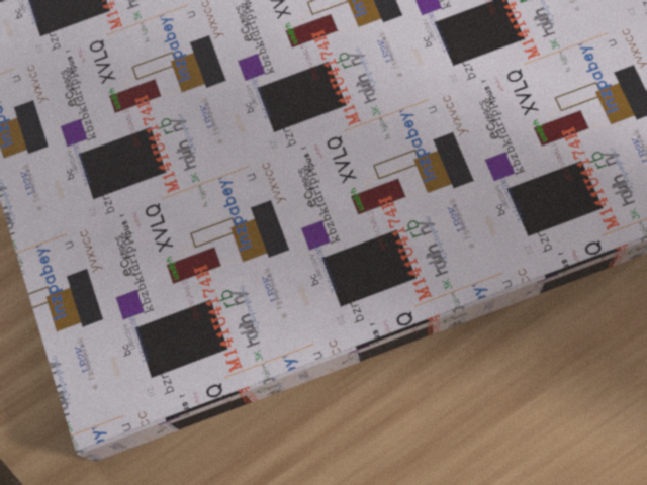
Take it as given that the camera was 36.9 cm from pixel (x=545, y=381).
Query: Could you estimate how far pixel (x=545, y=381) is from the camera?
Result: It's 36.9 cm away.
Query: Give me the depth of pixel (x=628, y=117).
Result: It's 36.9 cm away.
